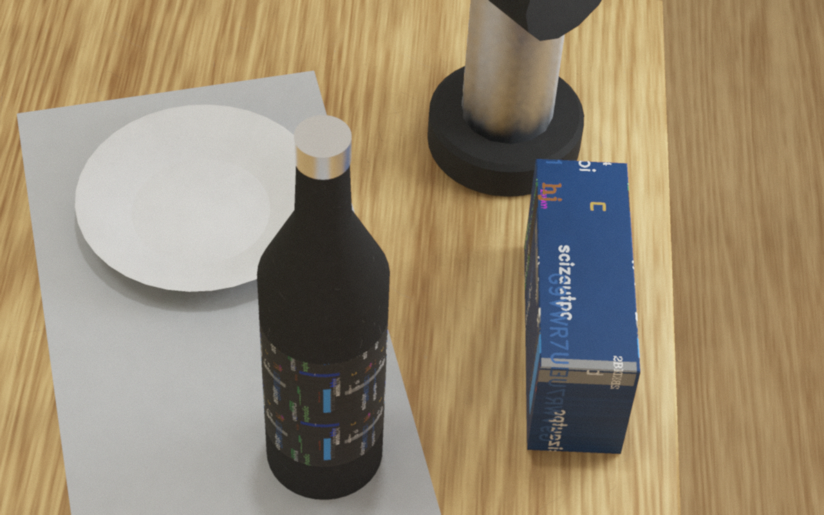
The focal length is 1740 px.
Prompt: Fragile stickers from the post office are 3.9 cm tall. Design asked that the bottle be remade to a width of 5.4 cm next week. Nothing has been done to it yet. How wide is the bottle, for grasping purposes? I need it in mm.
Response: The bottle: about 74 millimeters.

